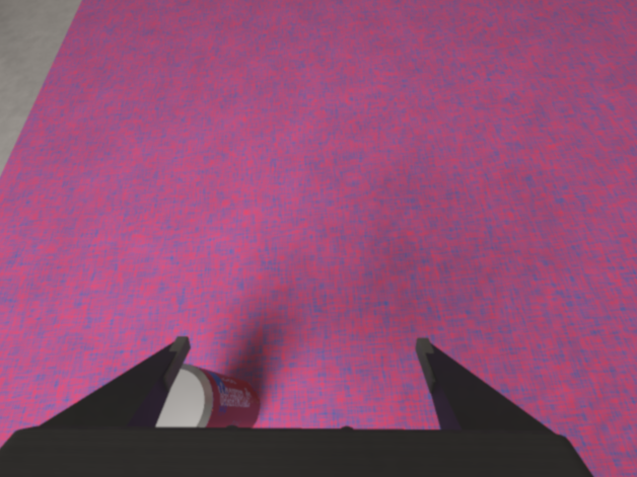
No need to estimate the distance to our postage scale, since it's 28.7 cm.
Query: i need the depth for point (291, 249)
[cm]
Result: 41.3
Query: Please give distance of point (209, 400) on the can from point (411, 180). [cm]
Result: 34.5
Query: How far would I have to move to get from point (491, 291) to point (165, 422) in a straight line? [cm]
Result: 32.8
